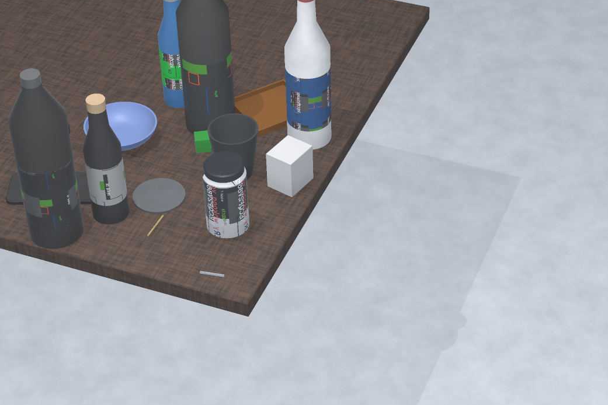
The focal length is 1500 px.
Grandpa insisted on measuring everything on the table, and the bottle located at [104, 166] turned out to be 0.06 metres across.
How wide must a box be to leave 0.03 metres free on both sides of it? 0.12 metres
